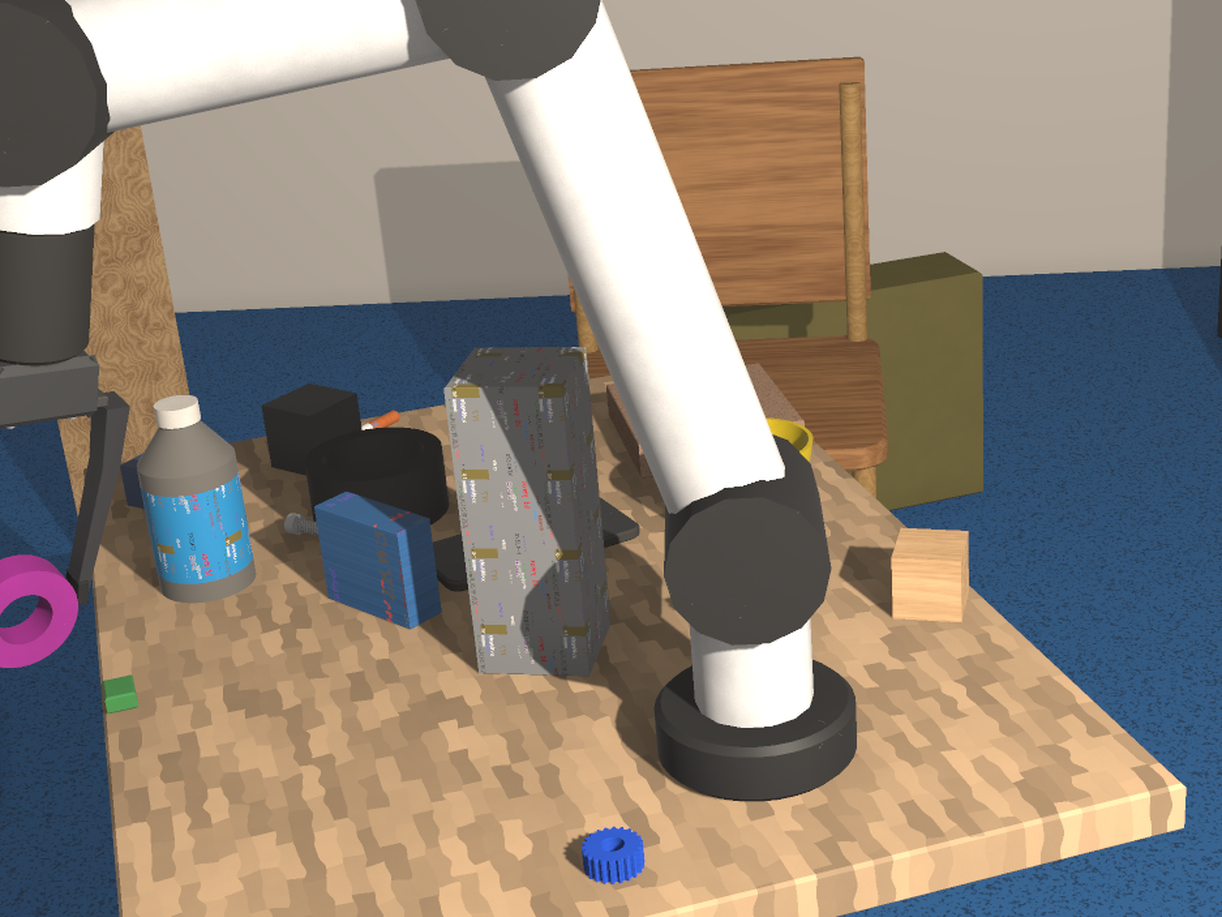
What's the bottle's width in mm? 65mm
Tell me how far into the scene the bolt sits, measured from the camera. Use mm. 1400mm
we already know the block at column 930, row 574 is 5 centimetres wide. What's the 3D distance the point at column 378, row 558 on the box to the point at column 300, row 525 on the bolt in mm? 178mm
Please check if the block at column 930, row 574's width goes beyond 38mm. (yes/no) Yes
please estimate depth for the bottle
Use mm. 1355mm
